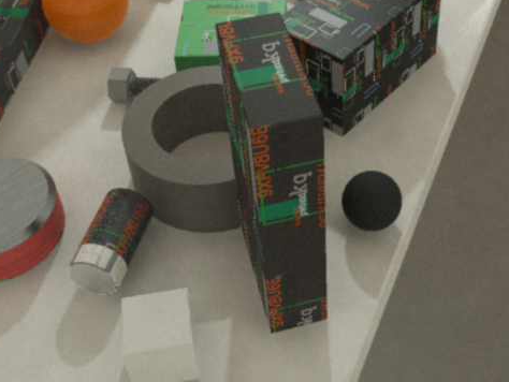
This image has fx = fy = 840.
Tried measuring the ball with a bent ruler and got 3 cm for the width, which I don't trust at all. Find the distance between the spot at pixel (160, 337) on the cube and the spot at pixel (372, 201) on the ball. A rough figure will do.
roughly 16 cm
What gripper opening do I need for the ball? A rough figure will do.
roughly 4 cm
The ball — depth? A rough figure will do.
roughly 53 cm
